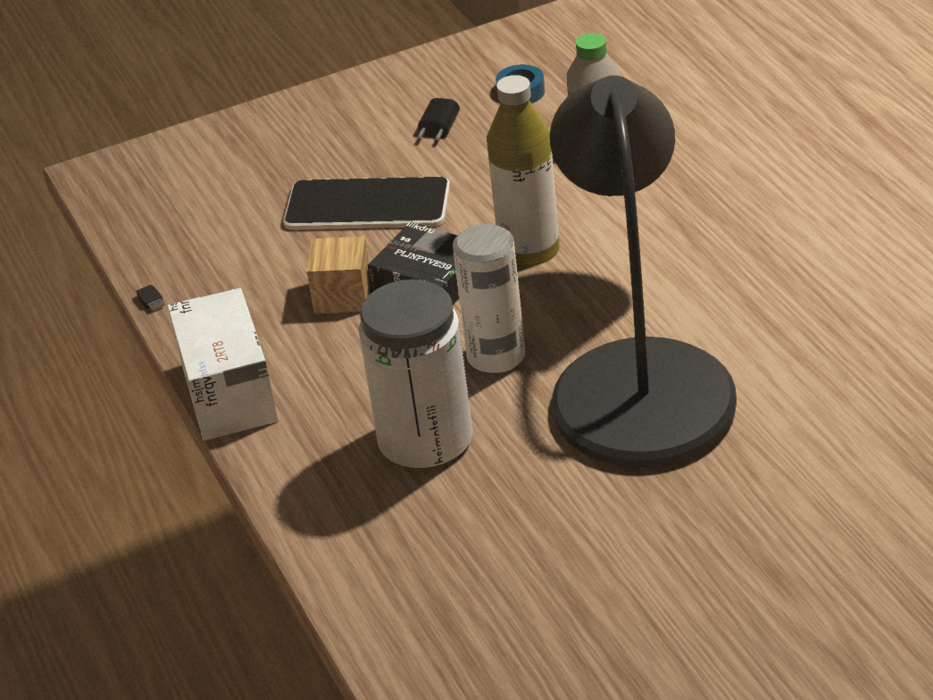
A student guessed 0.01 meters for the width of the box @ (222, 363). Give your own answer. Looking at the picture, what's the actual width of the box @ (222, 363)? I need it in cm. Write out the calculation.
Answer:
Distance ~ 171.2 cm
Opposite edges: (184, 373), (261, 353)
Span in pixels = sqrt((261 - 184)**2 + (373 - 353)**2) = 80 px
Focal length ~ 1990 px
Real span = distance * span in pixels / focal length = 171.2 * 80 / 1990 = 6.9 cm
